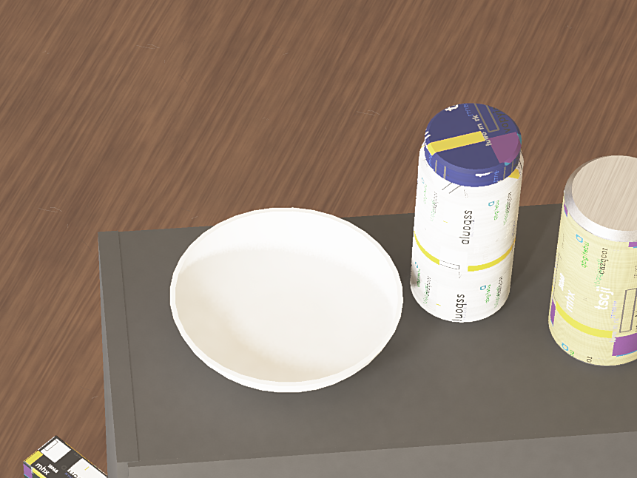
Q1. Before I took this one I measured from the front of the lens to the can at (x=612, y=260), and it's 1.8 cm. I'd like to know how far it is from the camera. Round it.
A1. That 1.8 cm doesn't fit this picture. I'd estimate 1.8 meters.

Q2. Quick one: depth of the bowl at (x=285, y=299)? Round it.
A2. 1.9 meters

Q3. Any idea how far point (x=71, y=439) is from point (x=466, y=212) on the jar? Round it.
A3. 1.7 meters

